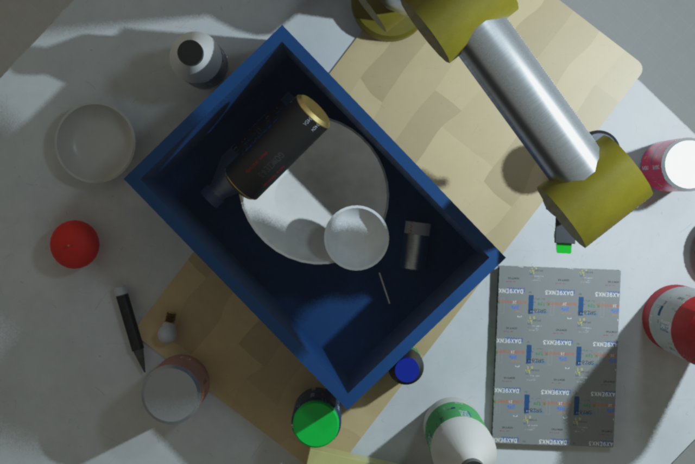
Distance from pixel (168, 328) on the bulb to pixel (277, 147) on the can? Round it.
approximately 32 centimeters
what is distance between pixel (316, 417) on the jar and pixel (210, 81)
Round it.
approximately 44 centimeters
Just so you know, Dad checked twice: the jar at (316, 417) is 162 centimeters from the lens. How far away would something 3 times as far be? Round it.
486 centimeters
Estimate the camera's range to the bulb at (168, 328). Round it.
approximately 170 centimeters
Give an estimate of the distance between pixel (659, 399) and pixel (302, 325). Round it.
approximately 48 centimeters
